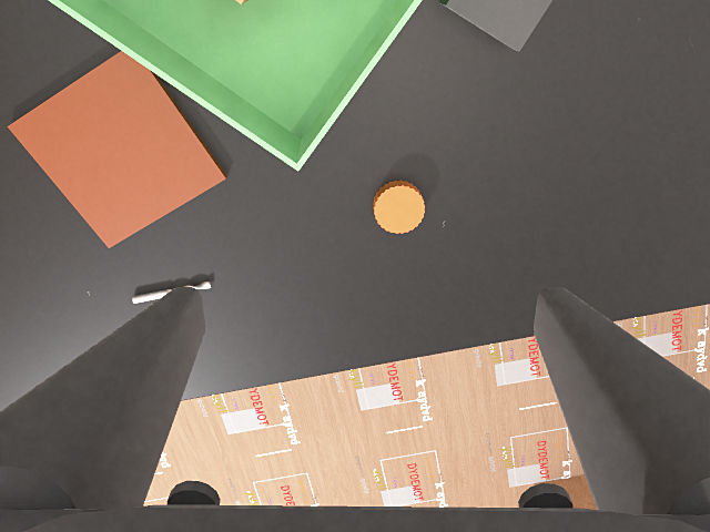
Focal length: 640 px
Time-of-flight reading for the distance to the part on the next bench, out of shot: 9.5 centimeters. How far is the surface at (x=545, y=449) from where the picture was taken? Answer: About 176.1 centimeters from the camera.
